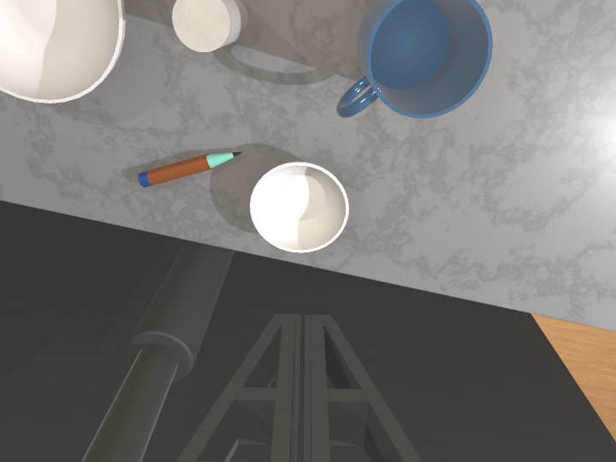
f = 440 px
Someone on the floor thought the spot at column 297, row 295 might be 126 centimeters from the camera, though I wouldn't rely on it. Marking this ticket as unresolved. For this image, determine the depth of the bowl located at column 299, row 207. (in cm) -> 48.9
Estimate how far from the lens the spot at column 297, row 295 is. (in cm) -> 92.8
